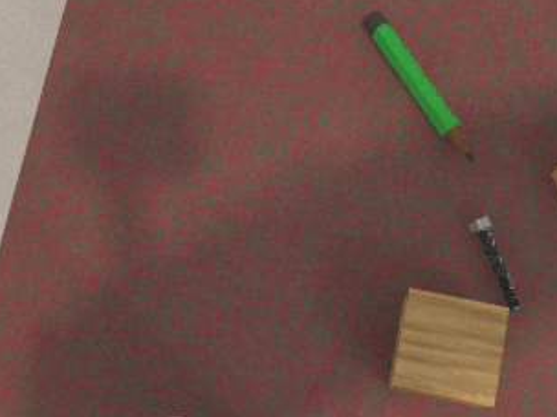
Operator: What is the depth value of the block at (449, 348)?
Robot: 26.3cm
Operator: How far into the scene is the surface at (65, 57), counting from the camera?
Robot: 36.5cm
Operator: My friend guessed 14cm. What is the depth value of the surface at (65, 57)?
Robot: 36.5cm
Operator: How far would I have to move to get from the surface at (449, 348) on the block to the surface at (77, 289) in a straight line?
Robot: 17.7cm
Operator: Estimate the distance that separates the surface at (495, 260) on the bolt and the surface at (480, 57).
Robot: 10.4cm
